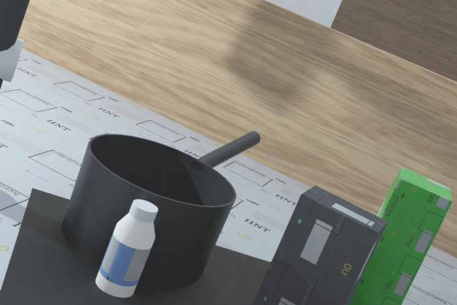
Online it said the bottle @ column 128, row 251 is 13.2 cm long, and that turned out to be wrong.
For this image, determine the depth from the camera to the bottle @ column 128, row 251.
92.1 cm.
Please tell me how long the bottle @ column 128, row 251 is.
11.4 cm.
